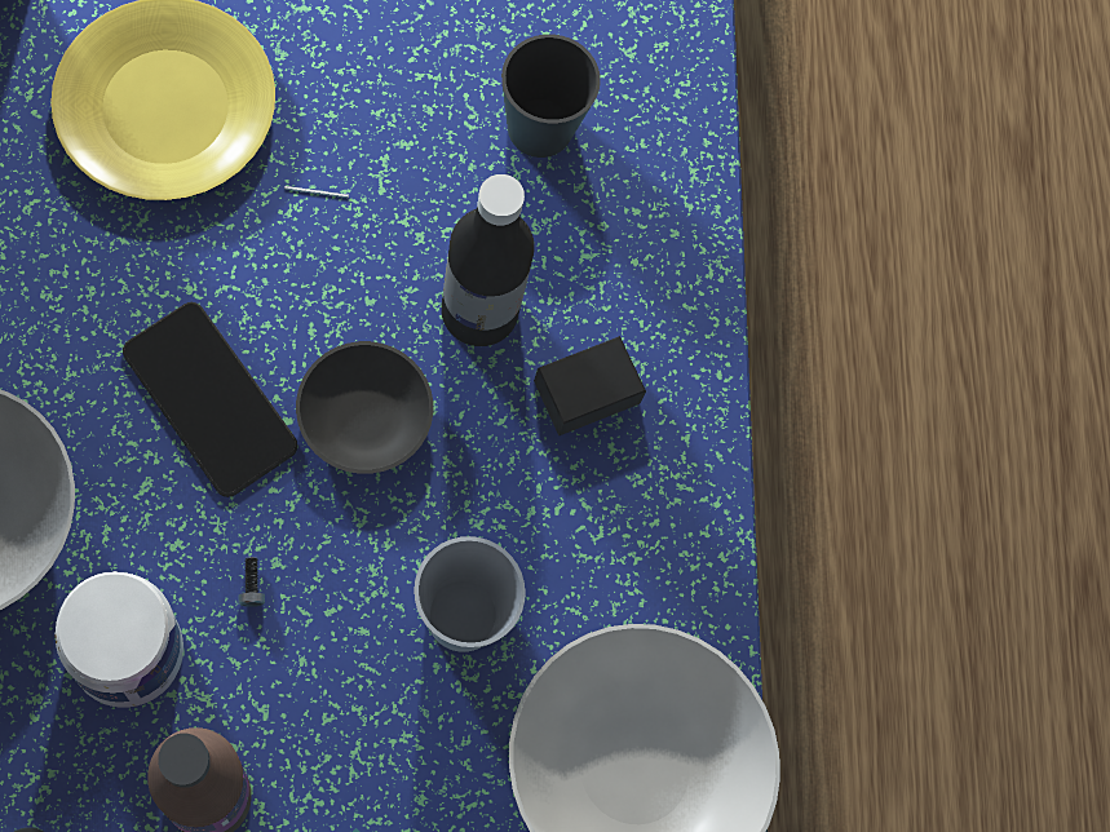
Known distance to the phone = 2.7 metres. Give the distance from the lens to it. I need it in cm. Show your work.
Depth = 270.0 cm (your figure)
So the depth is 270.0 cm.
